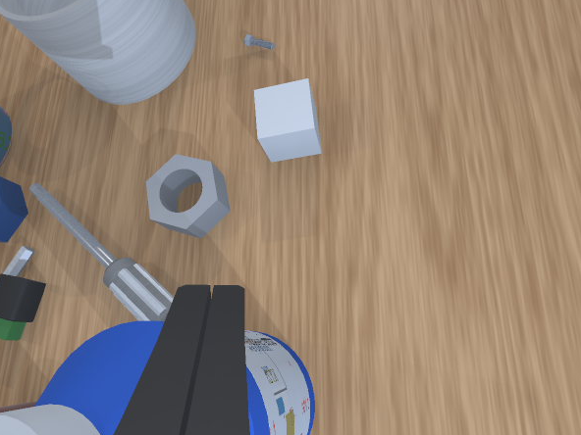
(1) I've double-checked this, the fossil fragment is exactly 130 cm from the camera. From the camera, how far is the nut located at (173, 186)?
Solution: Roughly 23 cm.
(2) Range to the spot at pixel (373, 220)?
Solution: It's 21.3 cm away.
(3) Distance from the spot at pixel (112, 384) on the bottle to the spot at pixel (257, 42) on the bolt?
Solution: I get 22 cm.
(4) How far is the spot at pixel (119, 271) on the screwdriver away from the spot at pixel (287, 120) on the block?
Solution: Somewhere around 11.6 cm.
